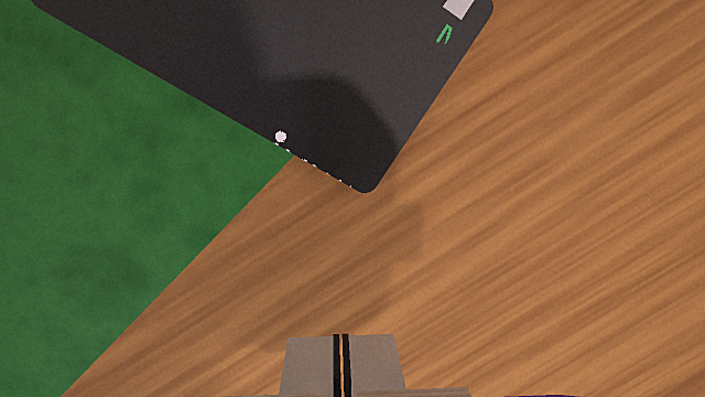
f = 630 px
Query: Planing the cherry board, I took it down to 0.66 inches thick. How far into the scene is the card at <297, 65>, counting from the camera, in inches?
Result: 5.6
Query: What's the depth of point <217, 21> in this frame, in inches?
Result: 5.3
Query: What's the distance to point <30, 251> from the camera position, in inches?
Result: 5.8
